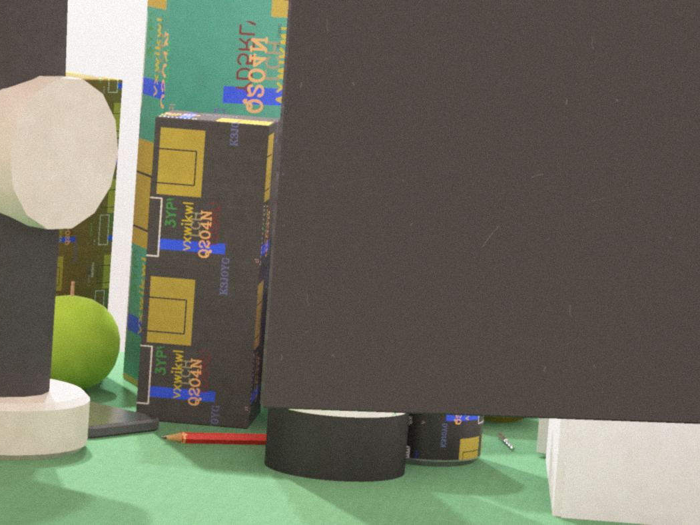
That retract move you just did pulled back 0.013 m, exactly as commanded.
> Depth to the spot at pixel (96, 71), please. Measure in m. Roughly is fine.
~2.7 m
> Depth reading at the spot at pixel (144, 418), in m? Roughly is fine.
~2 m
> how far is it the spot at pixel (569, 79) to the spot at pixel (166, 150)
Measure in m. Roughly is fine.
~0.5 m
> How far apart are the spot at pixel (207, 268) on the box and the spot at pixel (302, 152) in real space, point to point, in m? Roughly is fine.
~0.5 m
